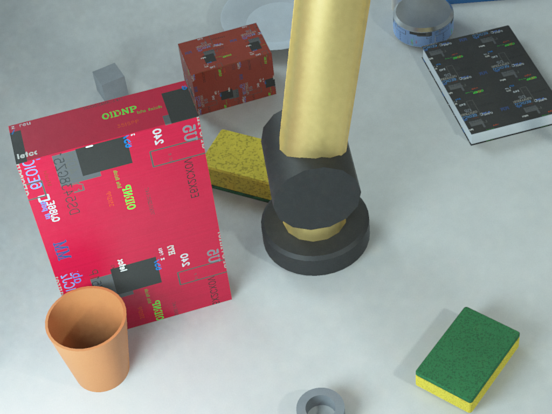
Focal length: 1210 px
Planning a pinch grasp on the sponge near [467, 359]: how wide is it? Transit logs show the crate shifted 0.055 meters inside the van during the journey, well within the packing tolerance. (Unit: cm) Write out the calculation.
Distance from the camera ≈ 130.5 cm
Edge pixels: (439, 338), (495, 378)
Span in the image = √((495 - 439)² + (378 - 338)²) = 69 px
Real span = distance from the camera × span in the image / focal length = 130.5 × 69 / 1210 = 7.4 cm
